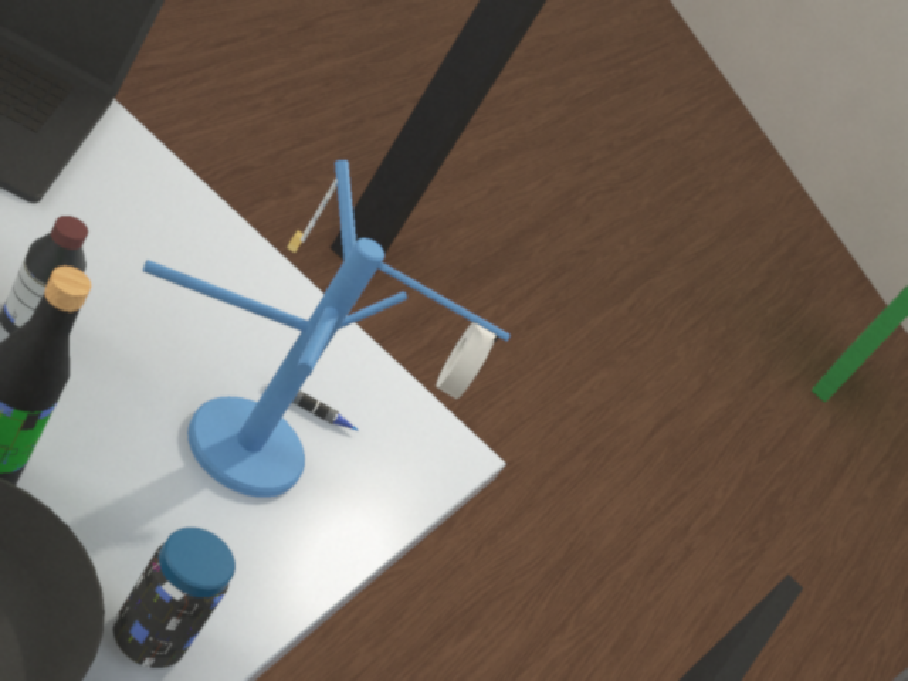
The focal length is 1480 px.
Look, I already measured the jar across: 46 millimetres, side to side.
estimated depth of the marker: 1113 millimetres
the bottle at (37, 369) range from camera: 847 millimetres
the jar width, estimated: 46 millimetres
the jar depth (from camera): 844 millimetres
